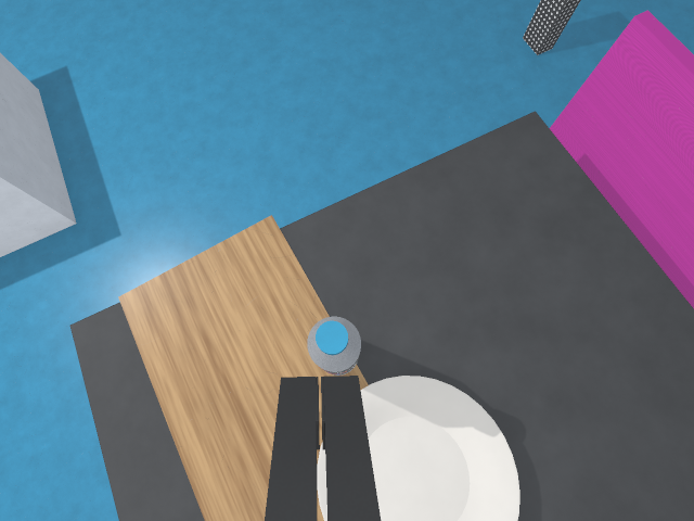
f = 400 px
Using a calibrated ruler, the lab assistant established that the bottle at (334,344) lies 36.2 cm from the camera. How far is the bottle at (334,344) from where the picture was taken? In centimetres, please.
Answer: That's 36.2 cm.
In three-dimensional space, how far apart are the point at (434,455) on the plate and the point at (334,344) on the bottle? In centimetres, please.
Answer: Straight line: 22.7 cm.
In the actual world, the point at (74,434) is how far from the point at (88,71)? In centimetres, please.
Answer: It comes to 149 cm.
